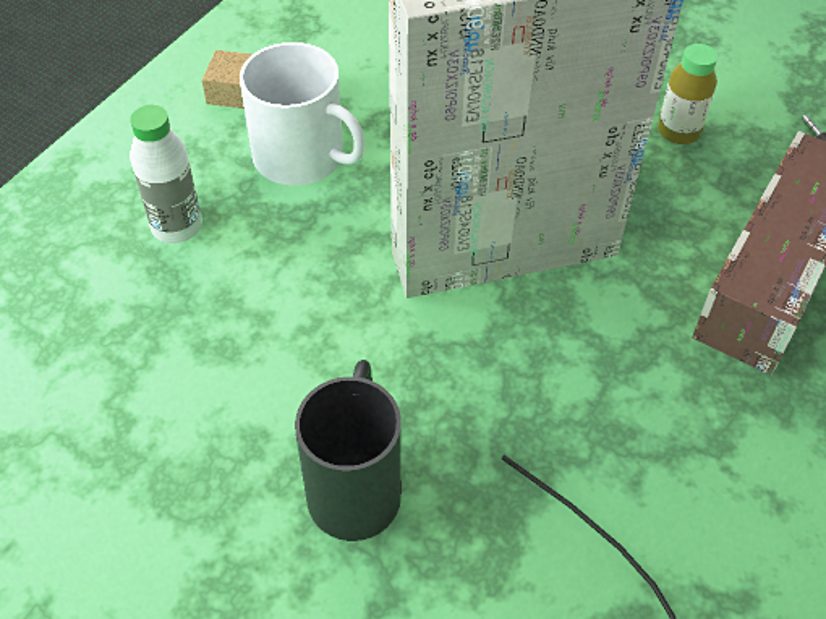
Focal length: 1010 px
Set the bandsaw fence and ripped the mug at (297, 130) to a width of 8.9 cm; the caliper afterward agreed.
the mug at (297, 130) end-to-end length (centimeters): 13
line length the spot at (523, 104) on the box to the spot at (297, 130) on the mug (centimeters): 25.1
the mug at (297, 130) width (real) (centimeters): 8.9
